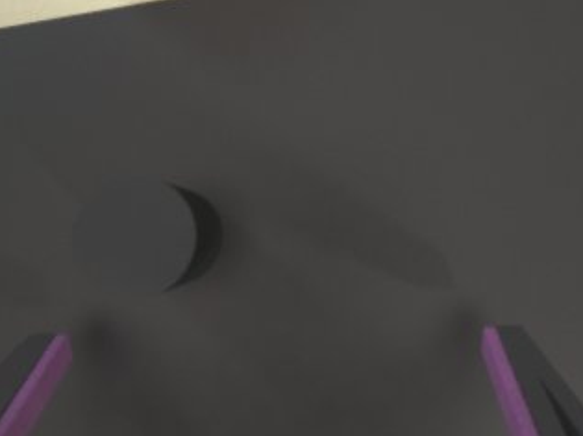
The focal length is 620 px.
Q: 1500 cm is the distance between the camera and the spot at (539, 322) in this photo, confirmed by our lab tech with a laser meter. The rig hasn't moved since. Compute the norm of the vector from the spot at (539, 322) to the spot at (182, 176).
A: About 7.2 cm
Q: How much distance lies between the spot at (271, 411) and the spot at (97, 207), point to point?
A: About 5 cm
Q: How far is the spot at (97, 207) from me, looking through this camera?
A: About 9.2 cm
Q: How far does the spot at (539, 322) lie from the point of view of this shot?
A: Roughly 11.4 cm. The 1500 cm figure must have the wrong number or unit.
